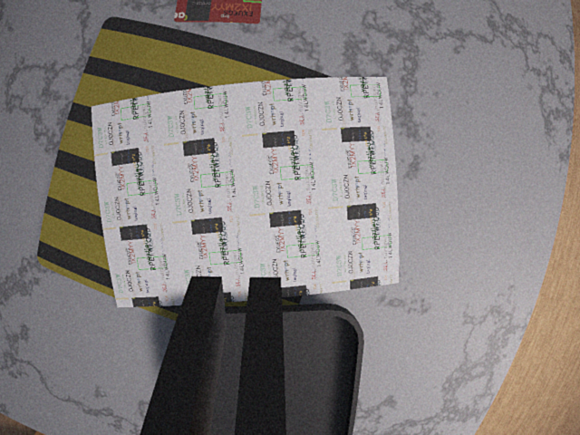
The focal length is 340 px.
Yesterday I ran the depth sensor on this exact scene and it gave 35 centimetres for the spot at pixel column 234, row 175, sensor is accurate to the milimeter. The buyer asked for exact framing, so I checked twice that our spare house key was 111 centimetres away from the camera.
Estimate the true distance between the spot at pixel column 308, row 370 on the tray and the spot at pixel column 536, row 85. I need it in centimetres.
Approximately 49 centimeters
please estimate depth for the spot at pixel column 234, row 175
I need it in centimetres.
35 centimeters
